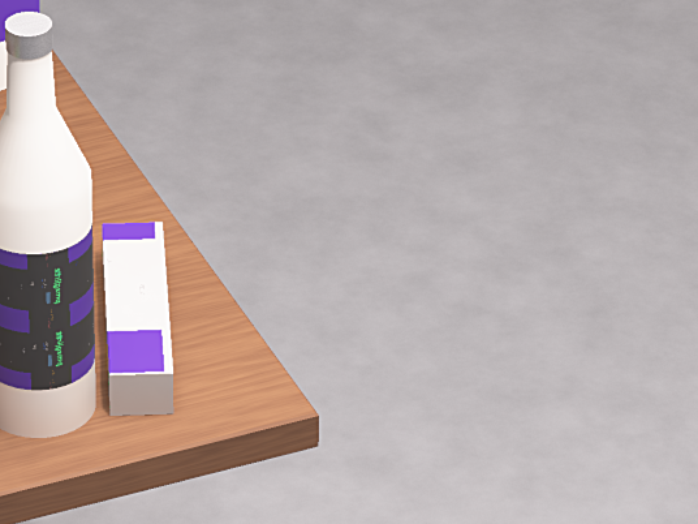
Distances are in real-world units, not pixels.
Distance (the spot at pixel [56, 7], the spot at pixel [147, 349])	1.8 m
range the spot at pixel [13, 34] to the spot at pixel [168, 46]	1.8 m
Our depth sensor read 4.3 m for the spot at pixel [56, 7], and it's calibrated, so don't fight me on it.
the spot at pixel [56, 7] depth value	4.3 m
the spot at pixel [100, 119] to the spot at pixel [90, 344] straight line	0.4 m
